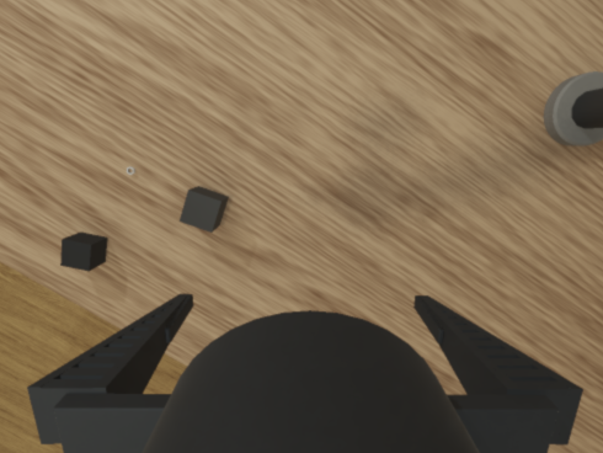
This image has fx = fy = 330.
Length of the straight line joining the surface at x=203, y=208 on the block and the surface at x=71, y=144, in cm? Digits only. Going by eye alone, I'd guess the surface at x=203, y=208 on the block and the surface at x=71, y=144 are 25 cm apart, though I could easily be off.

20.9

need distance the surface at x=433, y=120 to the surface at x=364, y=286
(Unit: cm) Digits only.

25.2

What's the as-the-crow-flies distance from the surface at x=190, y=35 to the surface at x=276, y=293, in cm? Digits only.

36.8

